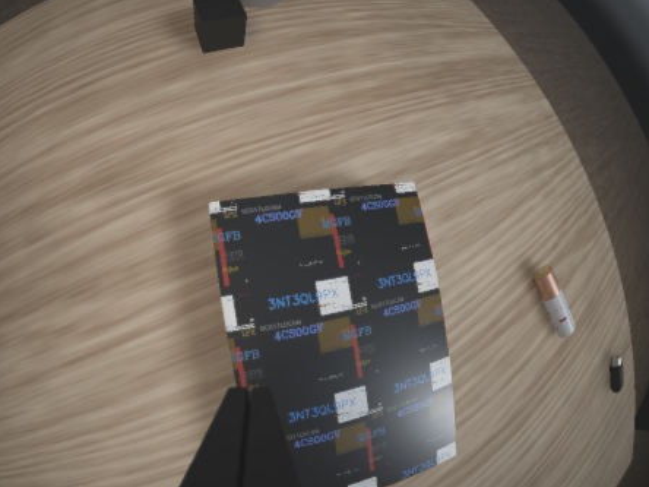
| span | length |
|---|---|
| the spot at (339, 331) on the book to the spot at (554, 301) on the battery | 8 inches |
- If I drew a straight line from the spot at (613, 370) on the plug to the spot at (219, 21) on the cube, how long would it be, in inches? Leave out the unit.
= 20.7
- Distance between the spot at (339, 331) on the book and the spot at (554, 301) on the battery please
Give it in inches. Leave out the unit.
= 8
